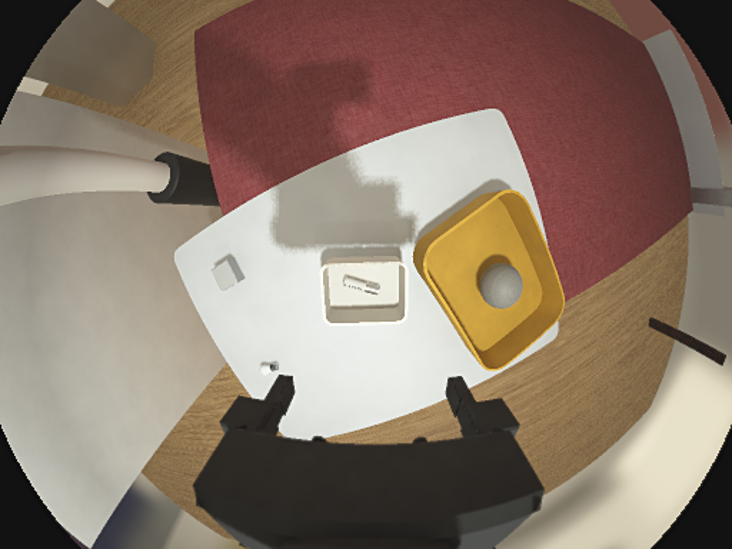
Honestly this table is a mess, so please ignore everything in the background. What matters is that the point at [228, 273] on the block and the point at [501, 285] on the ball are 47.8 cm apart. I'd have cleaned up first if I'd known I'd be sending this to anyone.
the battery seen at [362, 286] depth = 42.2 cm
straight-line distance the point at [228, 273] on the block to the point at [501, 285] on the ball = 47.8 cm
